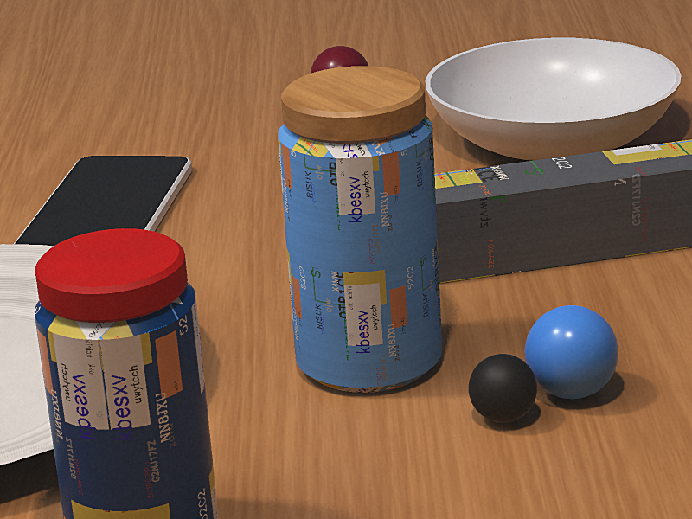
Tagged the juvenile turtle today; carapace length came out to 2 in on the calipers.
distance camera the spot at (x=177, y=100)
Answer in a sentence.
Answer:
The spot at (x=177, y=100) sits about 50.3 in away.
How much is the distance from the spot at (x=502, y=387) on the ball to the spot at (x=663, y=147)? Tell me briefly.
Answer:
Around 9.5 in, point to point.
